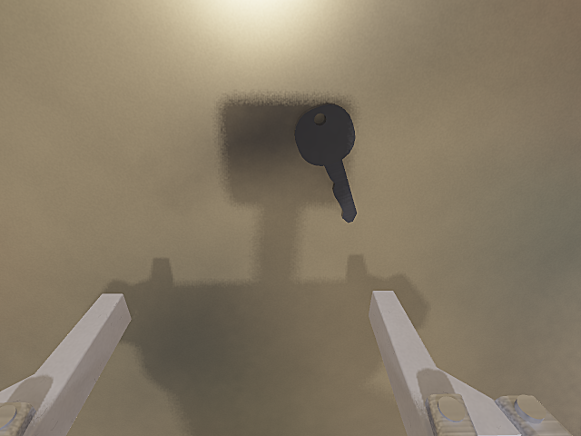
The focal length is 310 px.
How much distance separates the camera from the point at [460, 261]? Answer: I'd say 5.5 in.
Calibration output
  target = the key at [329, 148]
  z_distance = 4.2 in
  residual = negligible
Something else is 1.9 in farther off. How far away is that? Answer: That would be 6.1 in.
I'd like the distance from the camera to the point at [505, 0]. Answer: It's 3.6 in away.
